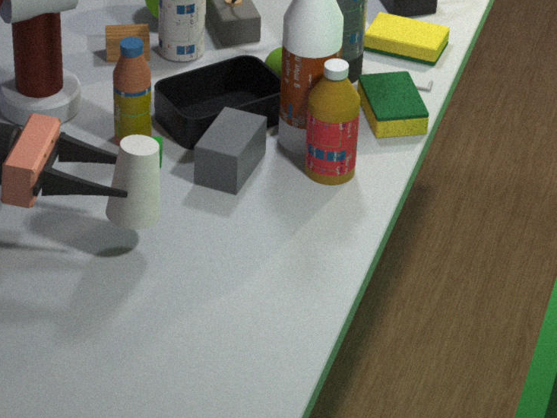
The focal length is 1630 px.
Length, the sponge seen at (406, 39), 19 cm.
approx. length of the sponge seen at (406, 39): 19 cm
